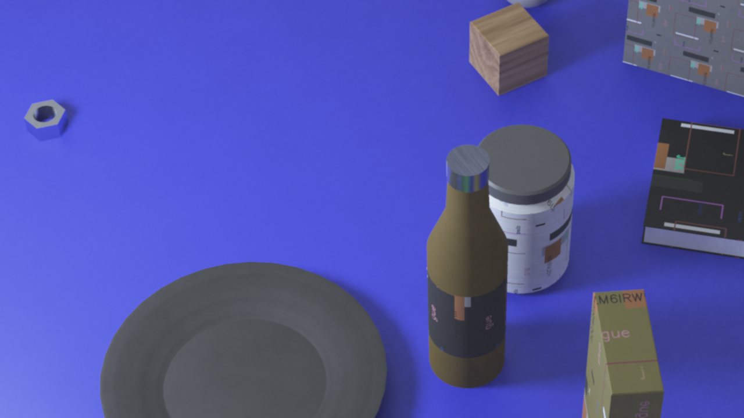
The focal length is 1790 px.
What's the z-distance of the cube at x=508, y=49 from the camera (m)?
1.58 m

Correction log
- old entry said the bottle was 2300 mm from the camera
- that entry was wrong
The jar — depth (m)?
1.38 m

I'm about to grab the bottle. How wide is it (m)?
0.06 m

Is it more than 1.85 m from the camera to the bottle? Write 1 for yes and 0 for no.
0

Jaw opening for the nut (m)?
0.04 m

